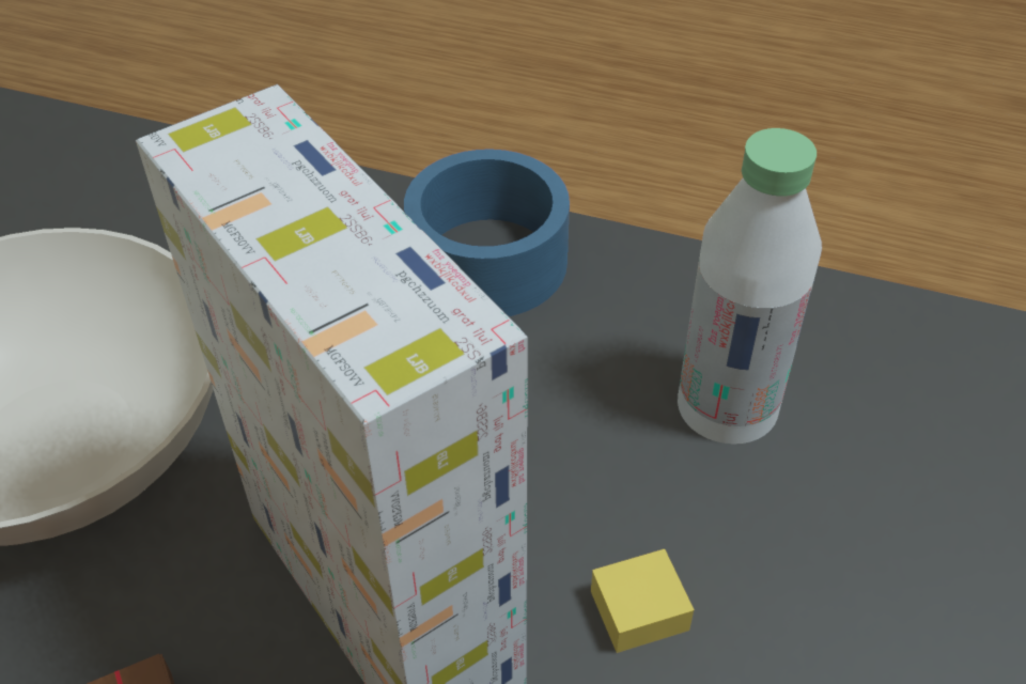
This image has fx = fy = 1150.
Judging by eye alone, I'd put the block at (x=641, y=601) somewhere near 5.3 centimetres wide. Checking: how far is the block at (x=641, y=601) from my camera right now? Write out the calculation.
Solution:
Physical span ≈ 3.9 cm
Edge pixels: (600, 613), (682, 587)
Span in pixels = sqrt((682 - 600)^2 + (613 - 587)^2) = 86 px
Depth = focal length * physical span / span in pixels = 1150 * 3.9 / 86 = 52.2 cm
